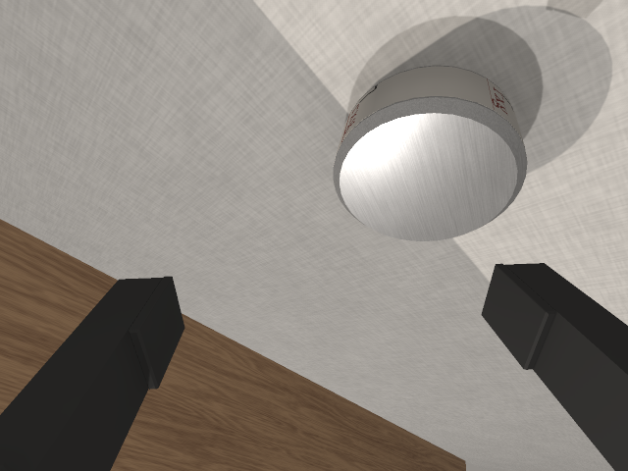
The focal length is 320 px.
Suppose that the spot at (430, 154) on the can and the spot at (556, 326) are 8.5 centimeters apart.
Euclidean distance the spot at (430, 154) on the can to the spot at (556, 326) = 8.5 centimeters
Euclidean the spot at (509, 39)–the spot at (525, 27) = 0.6 centimeters
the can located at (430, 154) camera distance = 14 centimeters
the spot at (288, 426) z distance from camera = 66.8 centimeters
